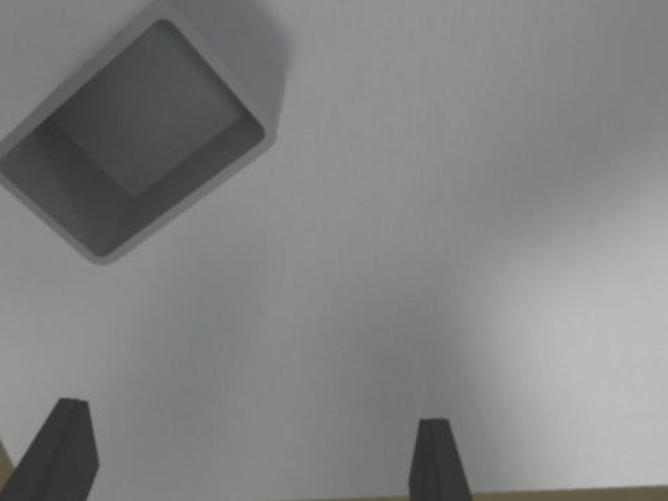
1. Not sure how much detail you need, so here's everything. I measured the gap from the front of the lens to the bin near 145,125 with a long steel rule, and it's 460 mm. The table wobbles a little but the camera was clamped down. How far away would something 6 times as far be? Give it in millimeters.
2760 mm.
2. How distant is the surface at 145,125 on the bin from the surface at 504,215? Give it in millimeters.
~267 mm.
